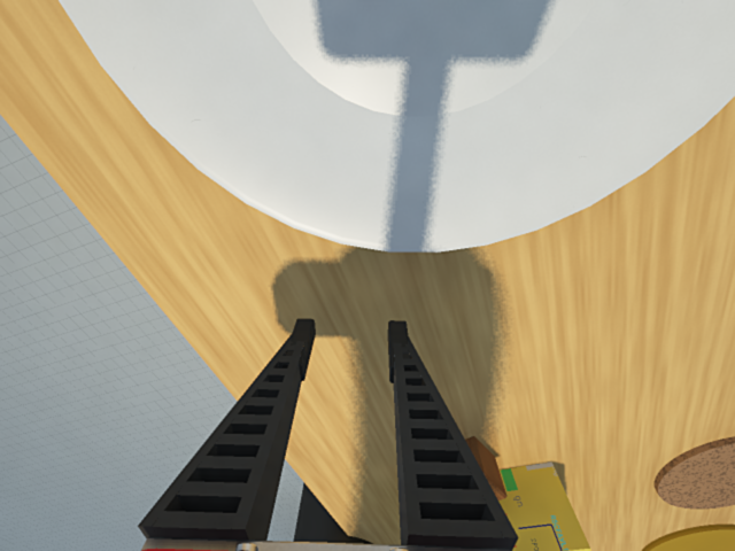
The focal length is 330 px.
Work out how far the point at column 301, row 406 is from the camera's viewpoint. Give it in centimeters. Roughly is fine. 21 centimetres.
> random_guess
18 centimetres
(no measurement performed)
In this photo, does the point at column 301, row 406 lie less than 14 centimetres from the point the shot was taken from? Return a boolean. False
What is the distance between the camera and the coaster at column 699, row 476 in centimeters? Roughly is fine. 24 centimetres.
